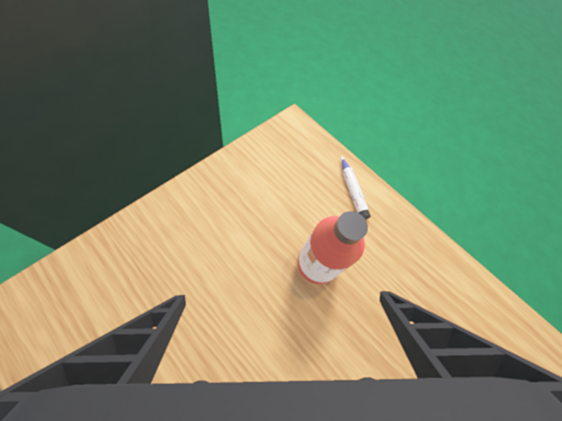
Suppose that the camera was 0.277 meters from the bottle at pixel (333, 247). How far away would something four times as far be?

1.108 meters

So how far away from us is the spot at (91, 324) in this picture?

0.322 meters

